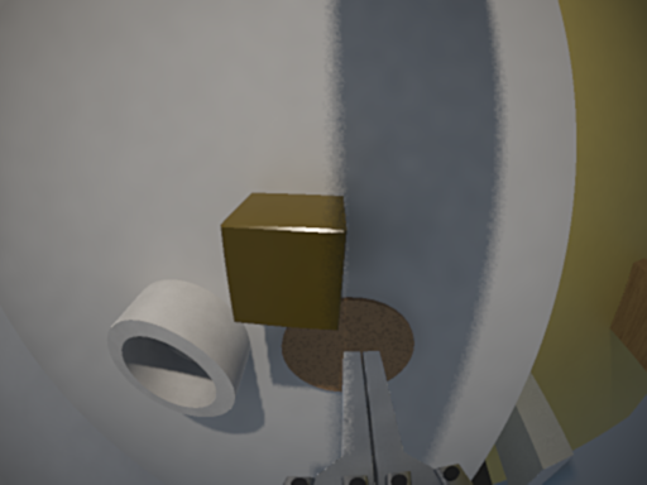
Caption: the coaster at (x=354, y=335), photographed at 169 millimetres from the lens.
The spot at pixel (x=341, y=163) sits 131 millimetres from the camera.
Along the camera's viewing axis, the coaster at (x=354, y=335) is 169 millimetres out.
